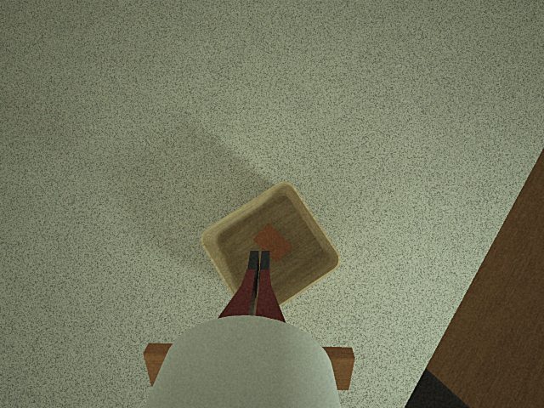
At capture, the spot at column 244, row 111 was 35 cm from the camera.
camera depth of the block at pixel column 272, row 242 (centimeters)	31
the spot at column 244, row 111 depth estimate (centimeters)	35
